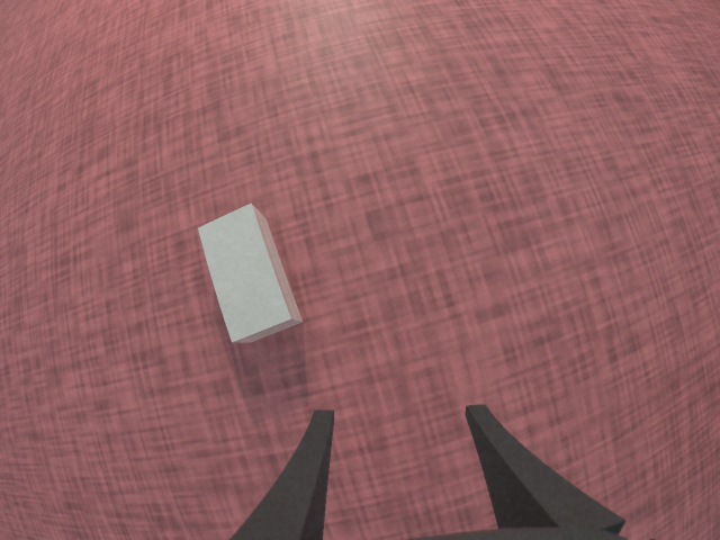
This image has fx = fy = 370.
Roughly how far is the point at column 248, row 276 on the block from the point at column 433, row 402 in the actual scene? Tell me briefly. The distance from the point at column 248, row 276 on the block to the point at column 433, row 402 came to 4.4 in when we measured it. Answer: It comes to 4.4 in.
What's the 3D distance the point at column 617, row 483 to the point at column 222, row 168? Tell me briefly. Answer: 12.2 in
